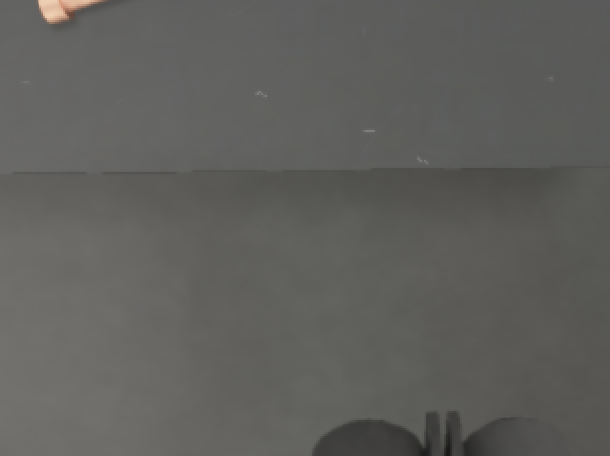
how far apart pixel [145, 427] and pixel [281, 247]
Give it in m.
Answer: 0.412 m
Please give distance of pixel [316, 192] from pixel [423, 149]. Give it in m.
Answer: 0.794 m
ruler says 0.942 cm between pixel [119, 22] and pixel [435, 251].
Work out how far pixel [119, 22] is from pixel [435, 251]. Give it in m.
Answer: Roughly 0.942 m. The 0.942 cm figure must have the wrong number or unit.
